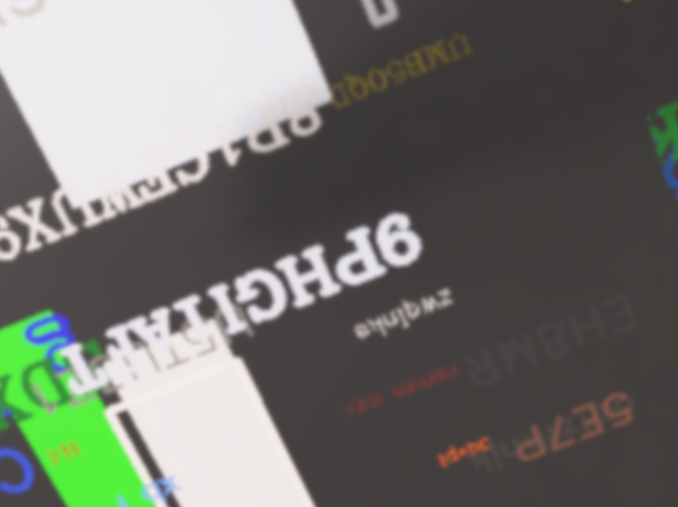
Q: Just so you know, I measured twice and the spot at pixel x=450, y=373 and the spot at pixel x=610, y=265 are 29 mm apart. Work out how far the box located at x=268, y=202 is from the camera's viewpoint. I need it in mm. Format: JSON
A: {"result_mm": 163}
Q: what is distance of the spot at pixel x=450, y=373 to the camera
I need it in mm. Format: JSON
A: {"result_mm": 177}
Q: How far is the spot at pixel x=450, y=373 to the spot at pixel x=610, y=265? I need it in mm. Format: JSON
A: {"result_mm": 29}
